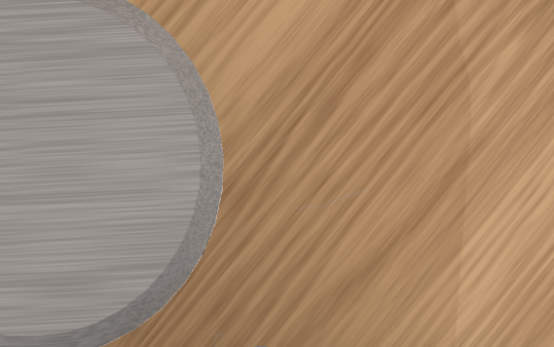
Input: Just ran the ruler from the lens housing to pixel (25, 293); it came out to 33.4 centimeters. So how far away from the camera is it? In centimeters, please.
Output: 33.4 centimeters
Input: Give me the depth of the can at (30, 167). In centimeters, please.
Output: 33.6 centimeters
